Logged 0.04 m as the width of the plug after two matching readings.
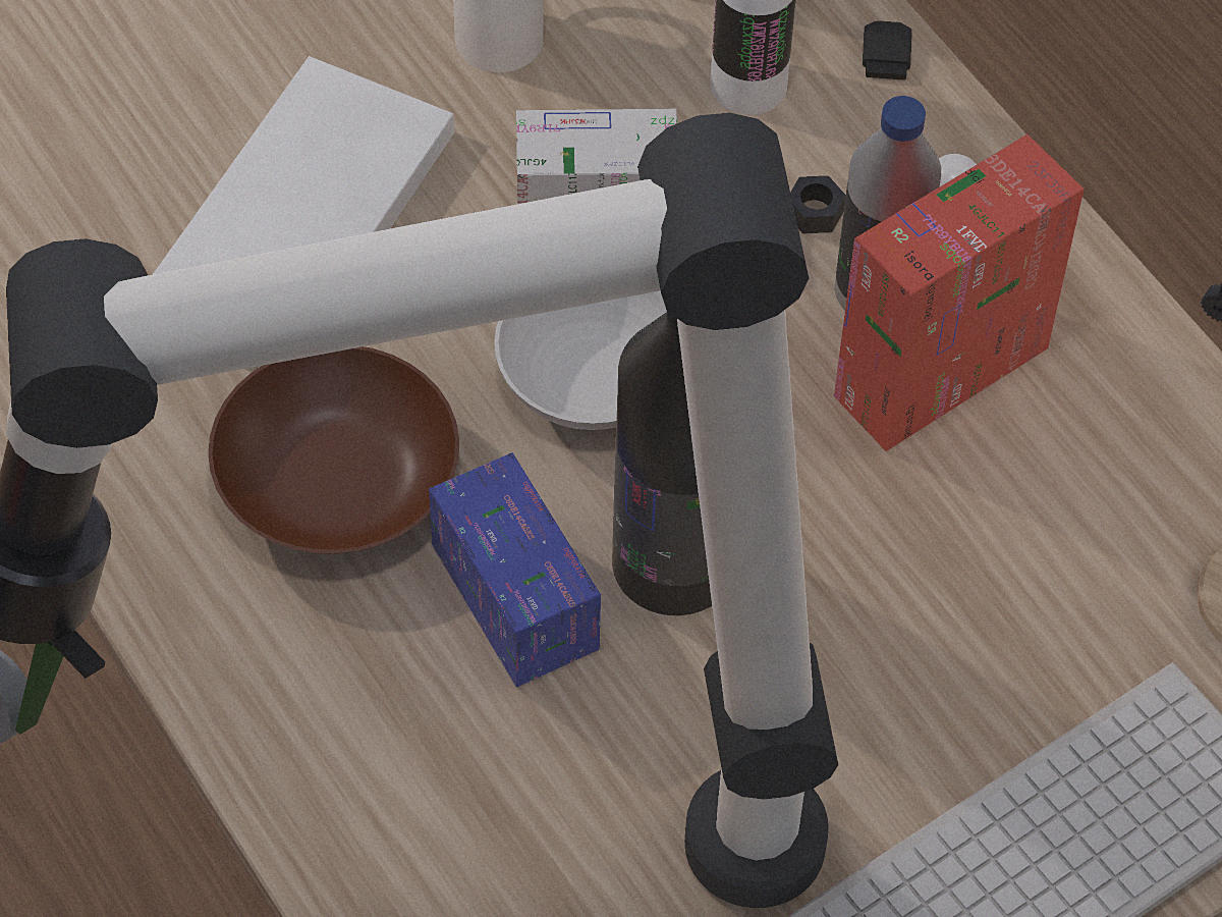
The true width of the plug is 0.04 m.
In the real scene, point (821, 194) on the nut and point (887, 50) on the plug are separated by 0.16 m, point to point.
